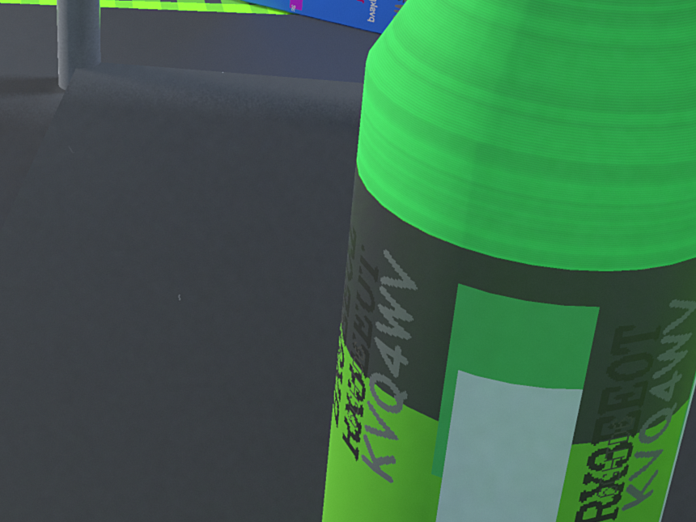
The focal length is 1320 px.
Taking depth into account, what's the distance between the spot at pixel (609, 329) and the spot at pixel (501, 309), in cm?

Around 1.8 cm

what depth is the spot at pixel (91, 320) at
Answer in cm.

Around 37.8 cm

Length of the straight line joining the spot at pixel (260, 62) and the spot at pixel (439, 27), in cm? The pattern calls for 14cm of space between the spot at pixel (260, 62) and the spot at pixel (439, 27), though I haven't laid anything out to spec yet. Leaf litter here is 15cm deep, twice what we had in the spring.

Around 40.2 cm

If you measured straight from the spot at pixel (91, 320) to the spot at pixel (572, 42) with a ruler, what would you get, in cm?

Around 21.9 cm

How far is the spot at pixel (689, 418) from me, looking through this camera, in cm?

Around 35.9 cm

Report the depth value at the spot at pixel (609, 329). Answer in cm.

Around 20.7 cm

